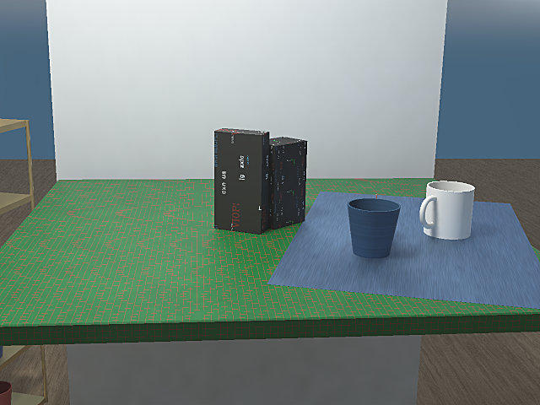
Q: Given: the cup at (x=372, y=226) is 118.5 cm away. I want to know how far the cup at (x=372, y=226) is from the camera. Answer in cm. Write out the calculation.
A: Distance from the camera = 118.5 cm (given)
No estimate is needed, so the answer is 118.5 cm.
